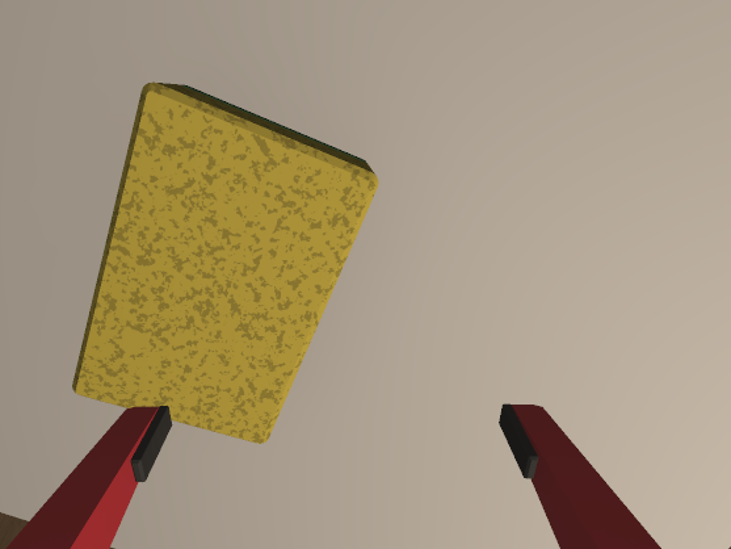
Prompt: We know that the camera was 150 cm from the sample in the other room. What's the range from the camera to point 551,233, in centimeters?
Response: 16.1 cm

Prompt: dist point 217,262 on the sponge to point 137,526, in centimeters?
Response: 14.9 cm

